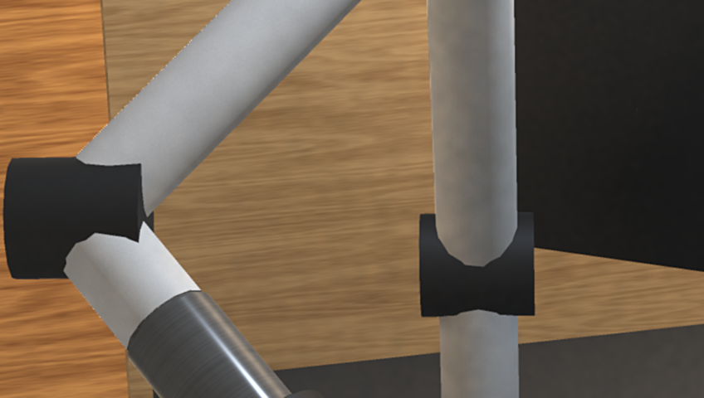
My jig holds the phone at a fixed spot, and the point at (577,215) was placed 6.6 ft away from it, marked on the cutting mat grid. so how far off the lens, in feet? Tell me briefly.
From what you told me, 6.6 ft.
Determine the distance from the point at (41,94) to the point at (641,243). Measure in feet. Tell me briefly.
It comes to 6.3 ft.
